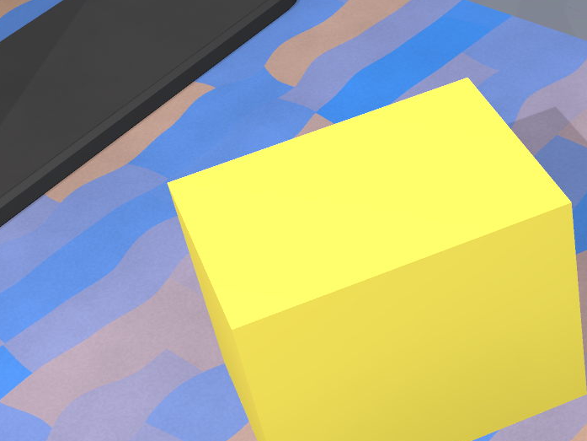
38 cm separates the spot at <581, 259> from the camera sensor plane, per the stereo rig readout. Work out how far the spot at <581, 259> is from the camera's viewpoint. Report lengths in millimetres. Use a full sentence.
Along the camera's viewing axis, the spot at <581, 259> is 380 millimeters out.

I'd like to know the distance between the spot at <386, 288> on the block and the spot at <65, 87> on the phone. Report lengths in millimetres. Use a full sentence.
Measured point to point, the spot at <386, 288> on the block and the spot at <65, 87> on the phone are 214 millimeters apart.

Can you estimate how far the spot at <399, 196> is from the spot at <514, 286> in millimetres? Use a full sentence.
The distance from the spot at <514, 286> to the spot at <399, 196> is 33 millimeters.

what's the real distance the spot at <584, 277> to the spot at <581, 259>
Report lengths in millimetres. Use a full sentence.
The vector from the spot at <584, 277> to the spot at <581, 259> has a length of 8 millimeters.

